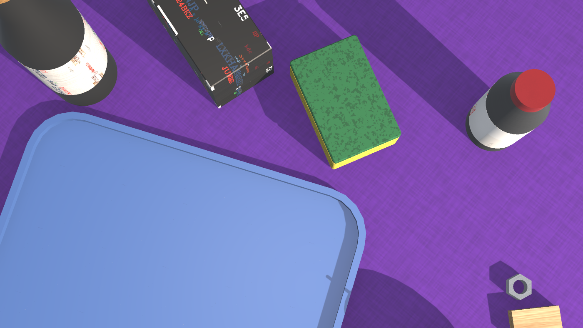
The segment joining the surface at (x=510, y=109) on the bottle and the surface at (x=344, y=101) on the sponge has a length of 14cm.
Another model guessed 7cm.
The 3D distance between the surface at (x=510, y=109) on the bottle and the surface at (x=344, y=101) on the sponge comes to 14cm.
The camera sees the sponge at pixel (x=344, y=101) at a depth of 67cm.
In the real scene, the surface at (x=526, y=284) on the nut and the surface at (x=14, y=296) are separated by 44cm, point to point.
